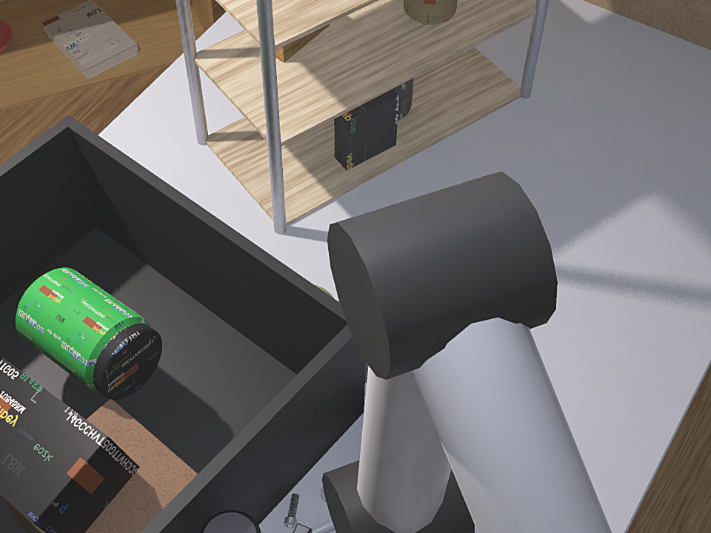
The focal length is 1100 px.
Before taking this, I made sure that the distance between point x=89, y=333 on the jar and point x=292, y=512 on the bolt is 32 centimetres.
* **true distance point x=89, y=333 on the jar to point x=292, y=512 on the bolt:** 32 centimetres
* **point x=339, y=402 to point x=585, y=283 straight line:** 42.7 centimetres
